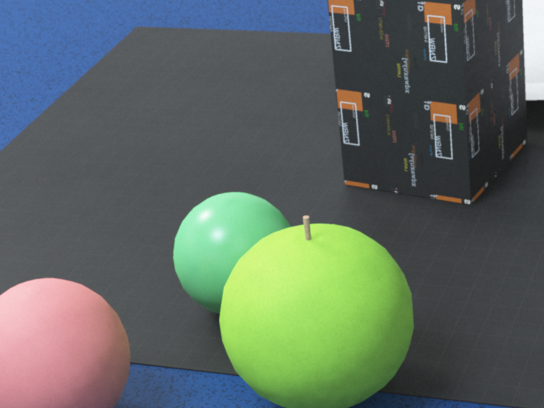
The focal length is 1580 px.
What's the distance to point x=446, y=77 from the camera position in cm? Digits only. 77.9
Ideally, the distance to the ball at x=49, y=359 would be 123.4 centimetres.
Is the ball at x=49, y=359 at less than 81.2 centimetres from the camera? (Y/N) Y.
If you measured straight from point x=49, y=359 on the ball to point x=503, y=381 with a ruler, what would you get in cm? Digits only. 19
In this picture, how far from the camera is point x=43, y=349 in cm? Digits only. 62.5
